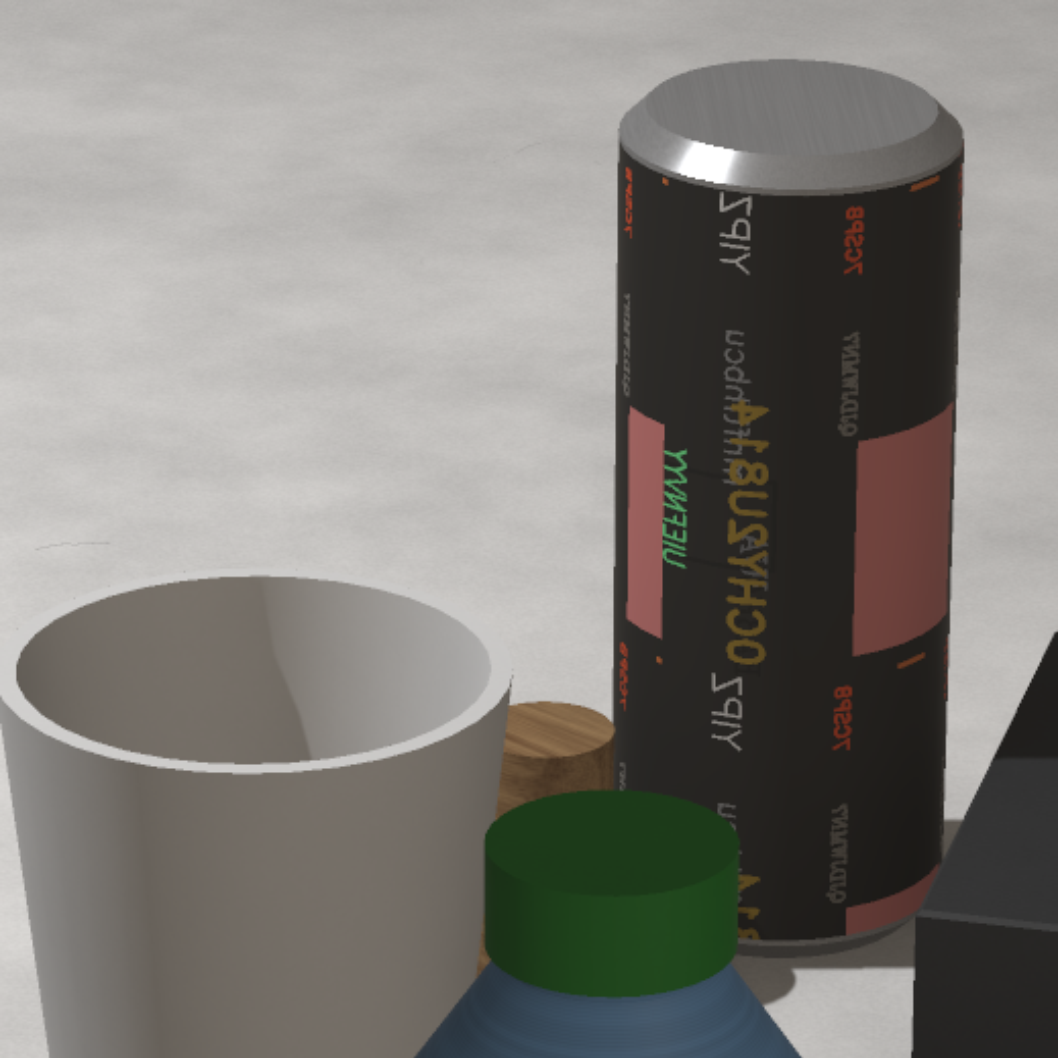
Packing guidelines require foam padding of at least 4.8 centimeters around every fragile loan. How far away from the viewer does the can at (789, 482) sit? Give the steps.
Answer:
Real size ≈ 14.0 cm
Opposite edges: (781, 957), (792, 60)
Size in pixels = √((792 − 781)² + (957 − 60)²) = 897 px
Focal length ≈ 7400 px
Depth = focal length × real size ÷ size in pixels = 7400 × 14.0 ÷ 897 = 115.5 cm
